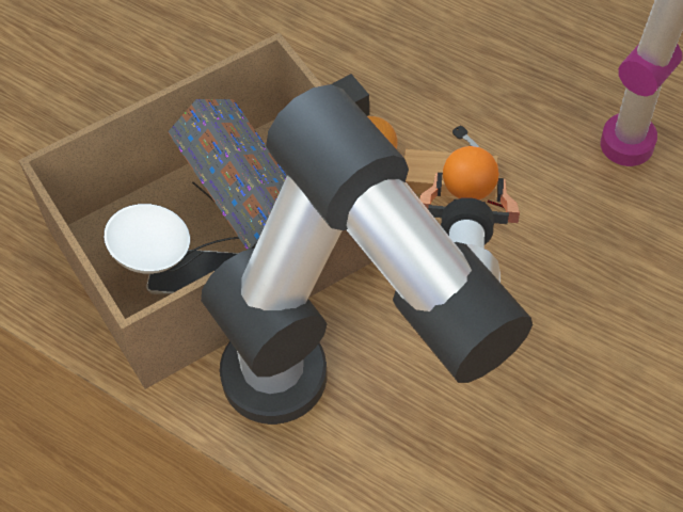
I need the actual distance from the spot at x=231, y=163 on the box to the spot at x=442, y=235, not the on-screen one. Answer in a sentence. Measured in 3D, the distance from the spot at x=231, y=163 on the box to the spot at x=442, y=235 is 0.36 m.
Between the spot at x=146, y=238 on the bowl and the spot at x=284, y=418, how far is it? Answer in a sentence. Taking depth into account, the spot at x=146, y=238 on the bowl and the spot at x=284, y=418 are 0.31 m apart.
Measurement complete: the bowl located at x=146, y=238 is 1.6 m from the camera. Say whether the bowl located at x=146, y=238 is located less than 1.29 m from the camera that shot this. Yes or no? No.
